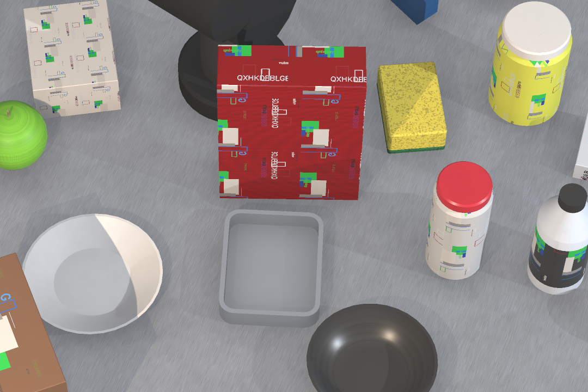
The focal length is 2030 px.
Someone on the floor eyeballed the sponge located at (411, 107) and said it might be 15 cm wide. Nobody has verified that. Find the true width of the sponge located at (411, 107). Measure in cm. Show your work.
Depth ≈ 238.5 cm
Endpoints: (381, 112), (441, 102)
Apparent size = √((441 − 381)² + (112 − 102)²) = 61 px
True size = depth × apparent size / focal length = 238.5 × 61 / 2030 = 7.2 cm
